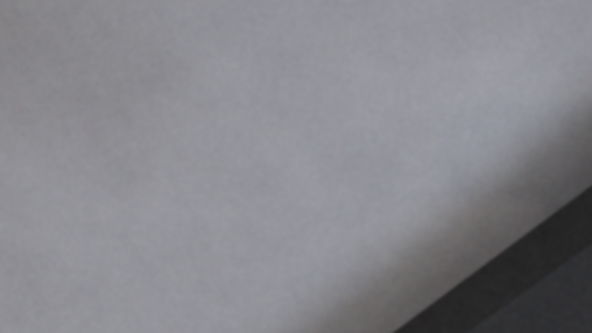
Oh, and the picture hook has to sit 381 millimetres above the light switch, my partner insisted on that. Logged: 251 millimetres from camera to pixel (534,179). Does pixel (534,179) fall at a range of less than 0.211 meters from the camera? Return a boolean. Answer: False
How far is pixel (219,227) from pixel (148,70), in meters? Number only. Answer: 0.067
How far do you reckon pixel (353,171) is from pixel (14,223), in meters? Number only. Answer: 0.133
